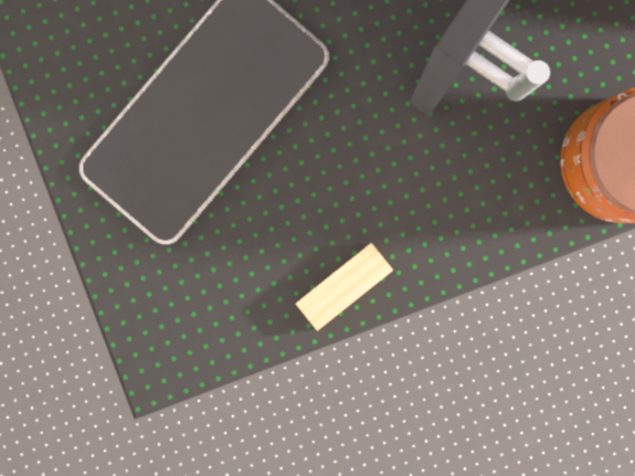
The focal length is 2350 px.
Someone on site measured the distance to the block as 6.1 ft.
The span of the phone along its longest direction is 0.7 ft.
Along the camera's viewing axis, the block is 6.1 ft out.
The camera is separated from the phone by 6.1 ft.
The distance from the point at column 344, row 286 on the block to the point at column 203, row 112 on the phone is 0.6 ft.
